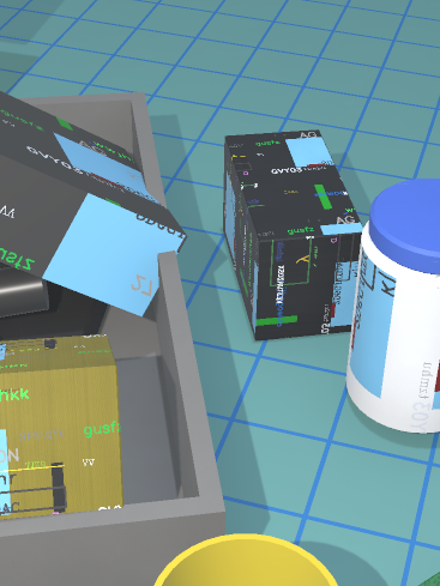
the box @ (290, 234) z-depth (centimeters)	70
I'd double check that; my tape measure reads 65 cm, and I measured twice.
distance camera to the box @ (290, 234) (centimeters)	65
